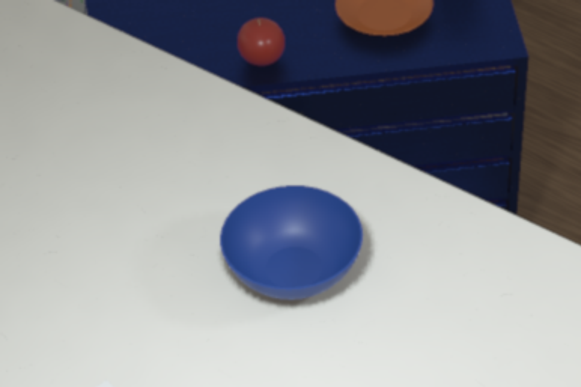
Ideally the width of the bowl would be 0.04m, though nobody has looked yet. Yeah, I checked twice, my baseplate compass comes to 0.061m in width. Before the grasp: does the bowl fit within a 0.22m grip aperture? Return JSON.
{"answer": true}
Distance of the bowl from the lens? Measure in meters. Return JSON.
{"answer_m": 1.95}
